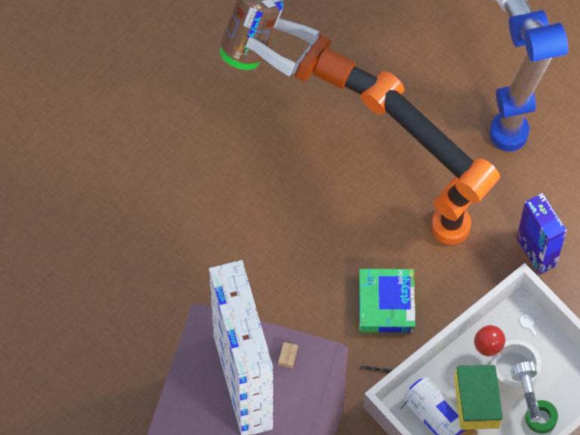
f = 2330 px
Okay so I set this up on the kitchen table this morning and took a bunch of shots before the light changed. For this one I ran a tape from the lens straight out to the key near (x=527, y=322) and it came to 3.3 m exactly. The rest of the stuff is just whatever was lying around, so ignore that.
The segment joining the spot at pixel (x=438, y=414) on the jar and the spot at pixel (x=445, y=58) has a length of 0.58 m.
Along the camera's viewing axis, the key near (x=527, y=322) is 3.3 m out.
